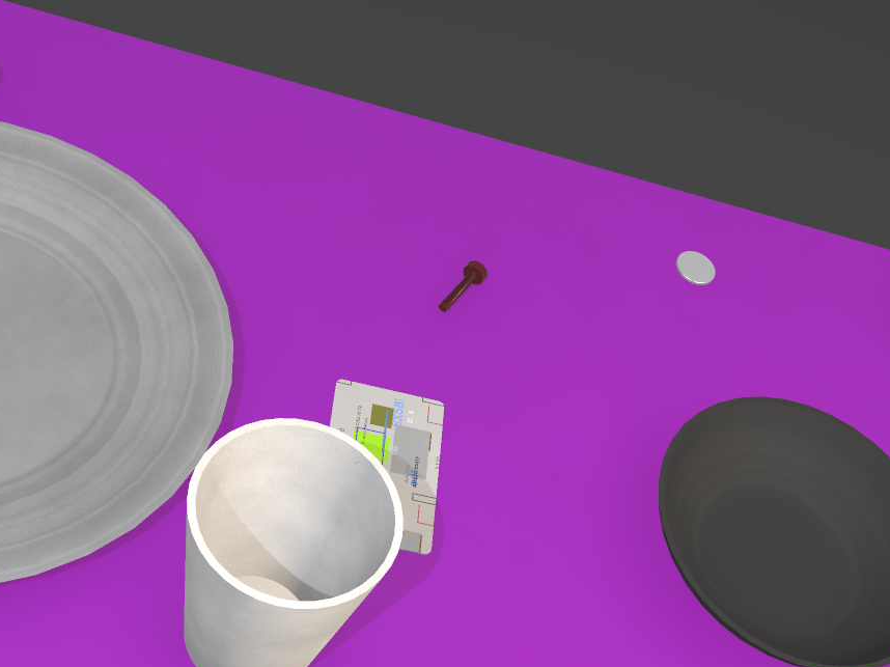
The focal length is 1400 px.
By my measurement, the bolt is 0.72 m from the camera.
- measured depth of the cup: 0.58 m
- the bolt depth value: 0.72 m
